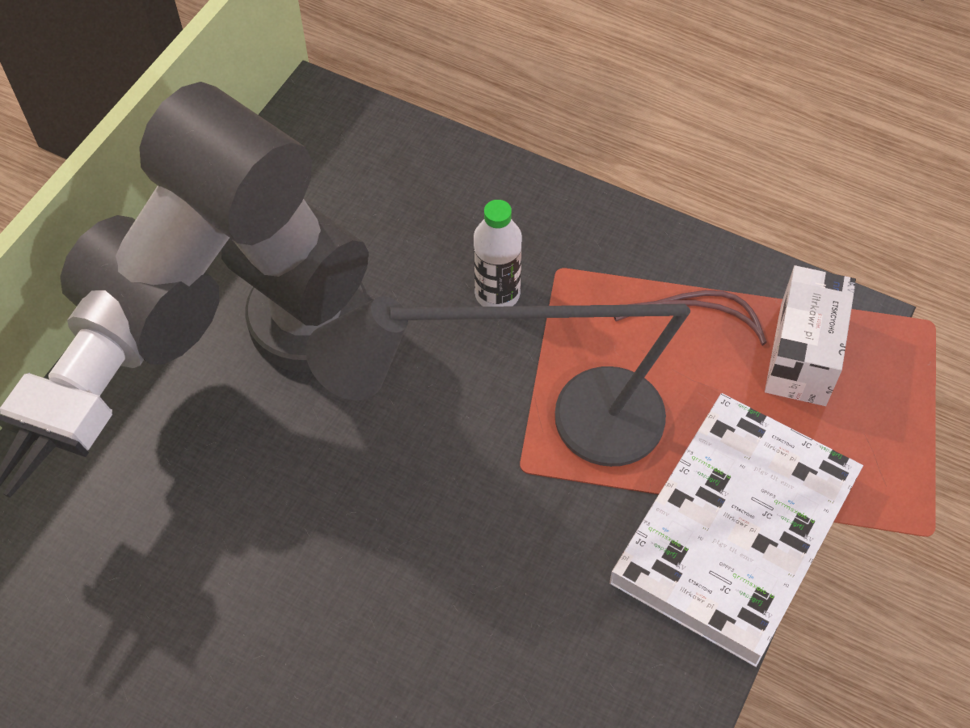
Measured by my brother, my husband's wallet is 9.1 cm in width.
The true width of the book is 17 cm.
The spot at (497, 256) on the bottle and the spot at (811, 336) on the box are 36 cm apart.
